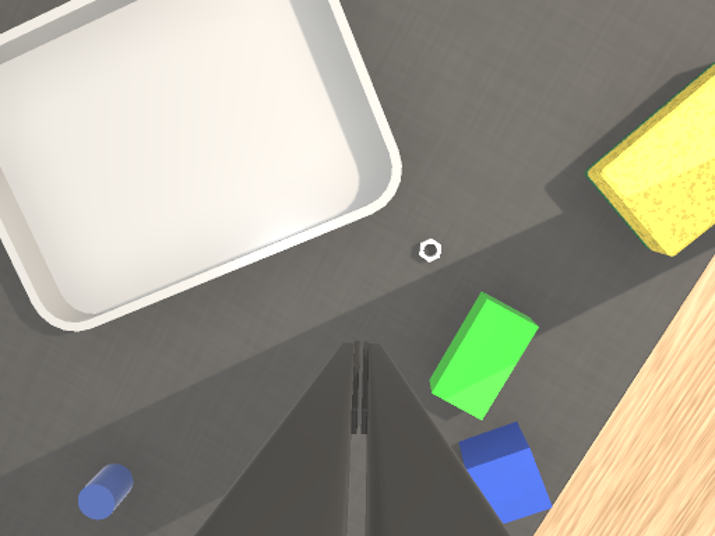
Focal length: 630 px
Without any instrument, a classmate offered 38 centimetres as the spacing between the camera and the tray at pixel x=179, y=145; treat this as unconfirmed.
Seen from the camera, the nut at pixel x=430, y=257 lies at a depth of 40 centimetres.
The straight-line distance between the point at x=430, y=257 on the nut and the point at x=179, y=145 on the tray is 17 centimetres.
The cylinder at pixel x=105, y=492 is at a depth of 41 centimetres.
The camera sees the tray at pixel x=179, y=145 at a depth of 40 centimetres.
